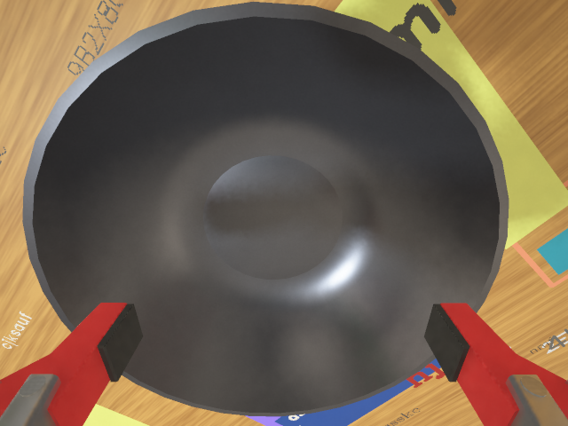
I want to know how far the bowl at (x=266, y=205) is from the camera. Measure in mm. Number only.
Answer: 141
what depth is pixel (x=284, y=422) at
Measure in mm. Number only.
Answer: 229
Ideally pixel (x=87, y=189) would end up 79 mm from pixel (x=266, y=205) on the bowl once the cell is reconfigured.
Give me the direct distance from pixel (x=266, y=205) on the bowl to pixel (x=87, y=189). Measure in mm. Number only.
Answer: 75
